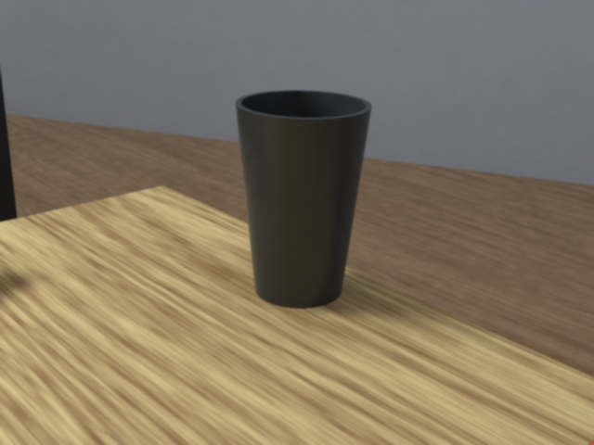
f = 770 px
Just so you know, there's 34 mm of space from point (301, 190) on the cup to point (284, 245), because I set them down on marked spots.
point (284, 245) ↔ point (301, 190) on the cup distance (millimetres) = 34
